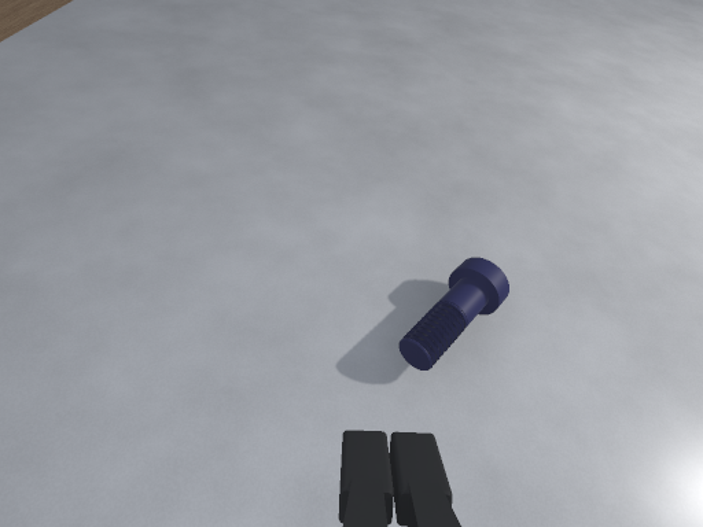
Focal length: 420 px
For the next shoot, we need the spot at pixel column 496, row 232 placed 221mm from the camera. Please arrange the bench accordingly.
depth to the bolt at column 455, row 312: 168mm
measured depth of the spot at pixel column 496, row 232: 230mm
